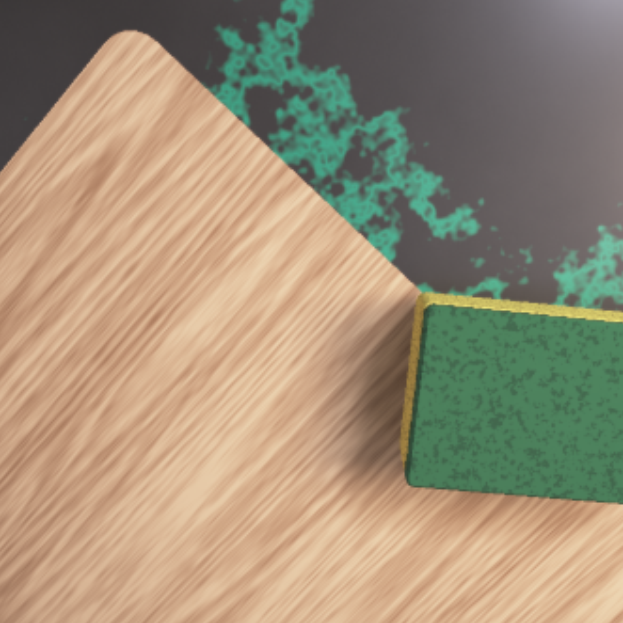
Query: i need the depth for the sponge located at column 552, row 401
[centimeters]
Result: About 19.2 centimetres.
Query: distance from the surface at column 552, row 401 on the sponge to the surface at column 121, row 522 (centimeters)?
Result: That's roughly 15.7 centimetres.
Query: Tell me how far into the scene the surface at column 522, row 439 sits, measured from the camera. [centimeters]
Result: Estimated at 19.4 centimetres.
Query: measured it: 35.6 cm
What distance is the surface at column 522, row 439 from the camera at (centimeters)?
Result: The answer is 35.6 centimetres.
